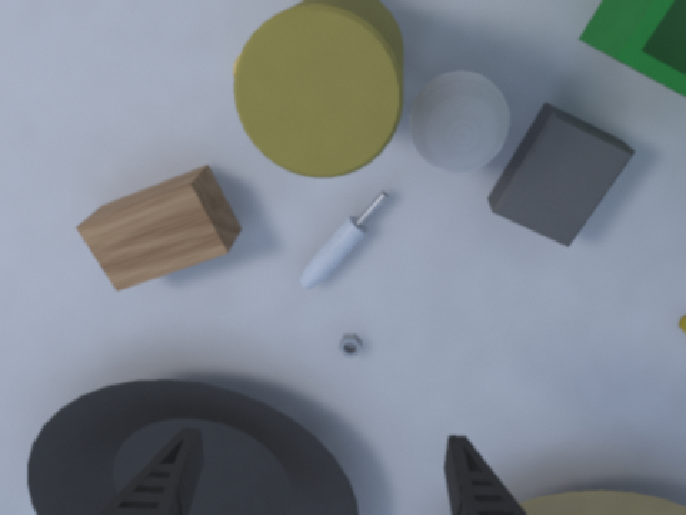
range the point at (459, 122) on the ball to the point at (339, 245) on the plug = 7.8 cm
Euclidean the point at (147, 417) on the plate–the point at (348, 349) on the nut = 11.1 cm
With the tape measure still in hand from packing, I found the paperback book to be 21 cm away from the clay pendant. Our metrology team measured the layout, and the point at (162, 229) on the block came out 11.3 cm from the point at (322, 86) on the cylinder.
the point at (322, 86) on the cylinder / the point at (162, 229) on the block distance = 11.3 cm
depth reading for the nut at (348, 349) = 28.6 cm
